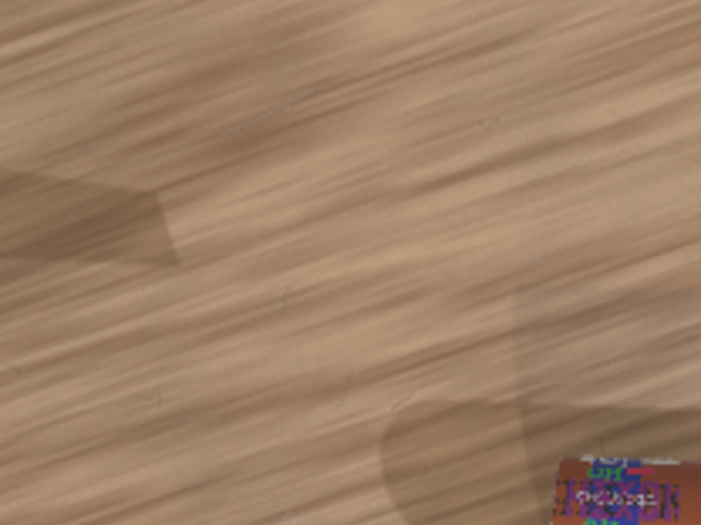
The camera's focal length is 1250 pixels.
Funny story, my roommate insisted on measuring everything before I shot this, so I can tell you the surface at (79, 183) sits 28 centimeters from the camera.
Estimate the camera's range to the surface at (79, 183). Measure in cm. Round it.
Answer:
28
